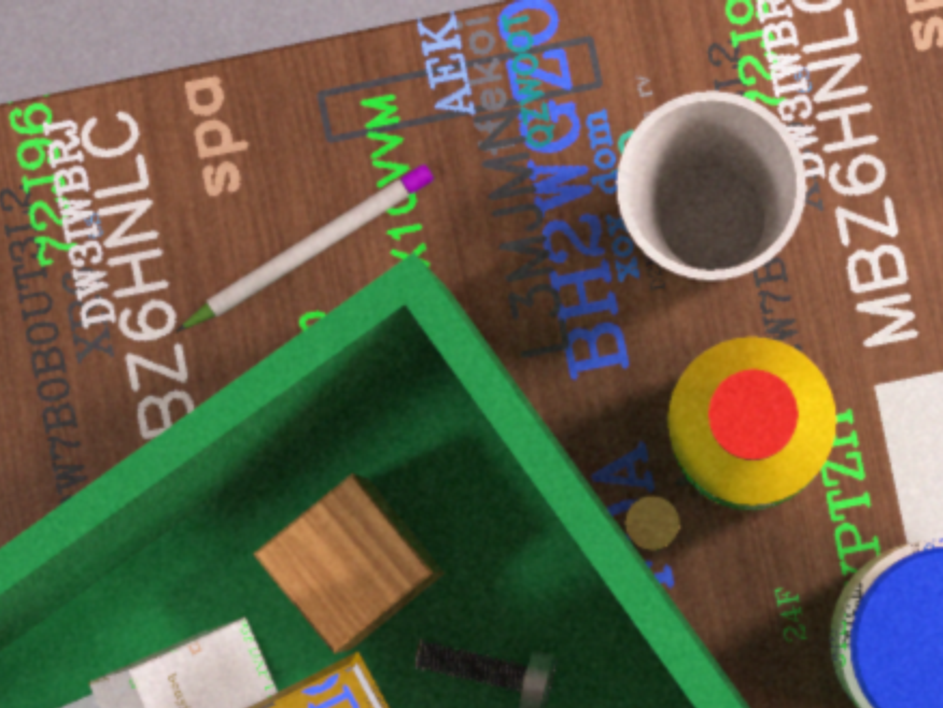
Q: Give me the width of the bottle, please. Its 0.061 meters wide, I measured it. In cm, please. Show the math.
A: Physical span = 6.1 cm (from the question)
Answer: 6.1 cm
